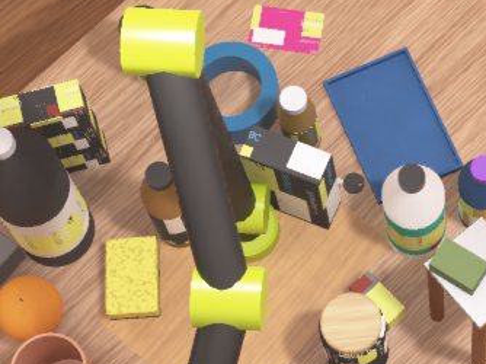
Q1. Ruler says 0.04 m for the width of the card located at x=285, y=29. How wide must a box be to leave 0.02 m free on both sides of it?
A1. Going by the figure you gave, it's 0.08 m.

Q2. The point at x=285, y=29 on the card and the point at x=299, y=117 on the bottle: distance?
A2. I get 0.15 m.

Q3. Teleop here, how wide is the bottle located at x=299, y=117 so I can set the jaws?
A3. 0.03 m

